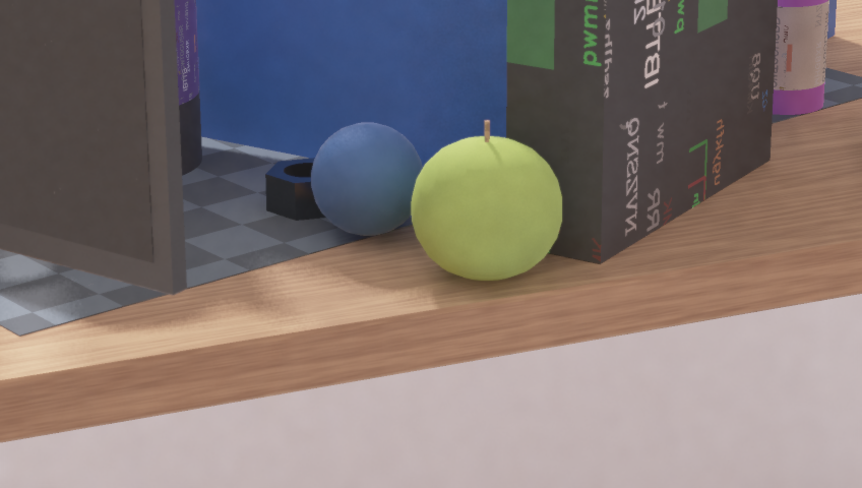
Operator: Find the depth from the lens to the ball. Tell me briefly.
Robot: The depth of the ball is 44.6 inches.
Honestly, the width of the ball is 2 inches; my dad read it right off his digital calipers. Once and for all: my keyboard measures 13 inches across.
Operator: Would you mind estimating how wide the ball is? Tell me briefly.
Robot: Measured across, the ball comes to 2 inches.
